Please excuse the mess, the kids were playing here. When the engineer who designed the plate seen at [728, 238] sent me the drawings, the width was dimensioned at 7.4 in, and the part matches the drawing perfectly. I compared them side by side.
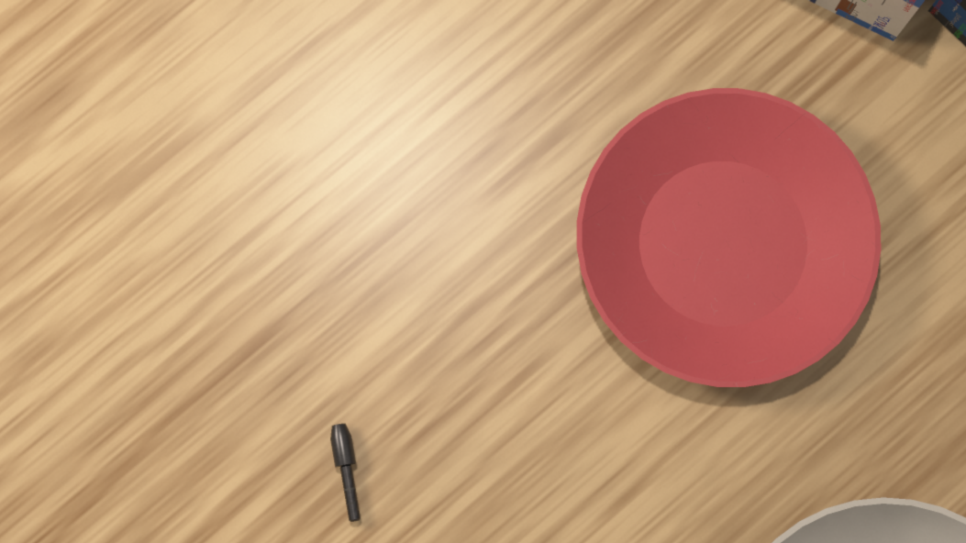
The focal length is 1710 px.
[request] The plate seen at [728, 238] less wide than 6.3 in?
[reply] no
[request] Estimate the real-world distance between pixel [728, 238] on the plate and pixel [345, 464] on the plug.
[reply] It comes to 11 in.
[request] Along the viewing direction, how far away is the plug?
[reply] The camera is 41.6 in from the plug.
